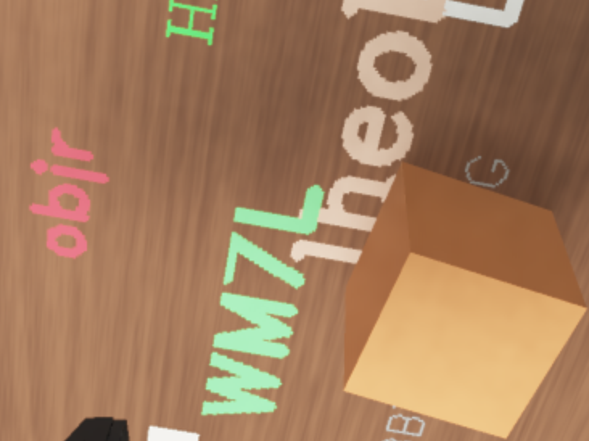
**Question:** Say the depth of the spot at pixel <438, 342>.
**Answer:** about 0.18 metres

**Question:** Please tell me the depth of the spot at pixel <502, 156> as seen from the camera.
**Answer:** about 0.199 metres

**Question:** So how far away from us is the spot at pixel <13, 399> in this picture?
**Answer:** about 0.245 metres

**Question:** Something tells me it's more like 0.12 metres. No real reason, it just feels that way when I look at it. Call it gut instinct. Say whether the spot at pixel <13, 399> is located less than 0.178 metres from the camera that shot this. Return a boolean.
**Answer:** false

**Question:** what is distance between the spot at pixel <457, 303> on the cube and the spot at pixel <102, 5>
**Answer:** about 0.094 metres

